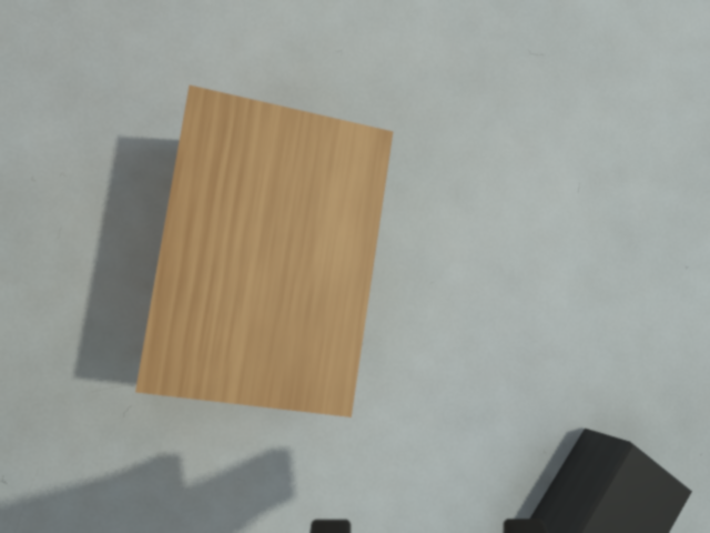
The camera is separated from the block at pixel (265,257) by 14.2cm.
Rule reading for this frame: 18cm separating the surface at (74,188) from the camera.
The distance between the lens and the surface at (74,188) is 18cm.
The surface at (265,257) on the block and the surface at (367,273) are 2.2cm apart.
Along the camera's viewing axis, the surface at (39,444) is 17.5cm out.
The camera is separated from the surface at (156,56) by 18.7cm.
